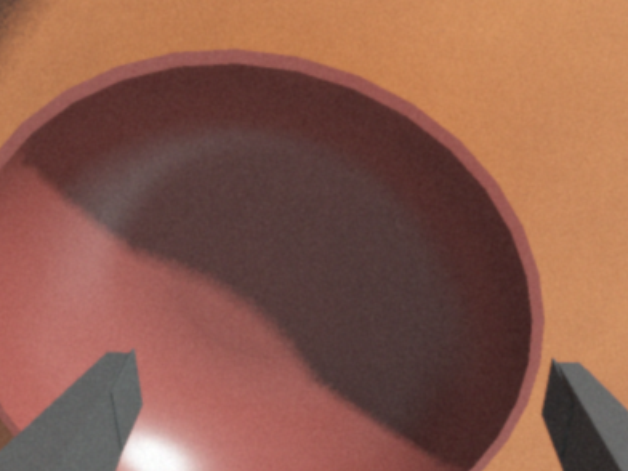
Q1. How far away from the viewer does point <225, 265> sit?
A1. 20.9 centimeters

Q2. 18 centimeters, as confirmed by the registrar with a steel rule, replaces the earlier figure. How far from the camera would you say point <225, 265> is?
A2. 18 centimeters

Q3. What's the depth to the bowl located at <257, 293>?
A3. 18.3 centimeters

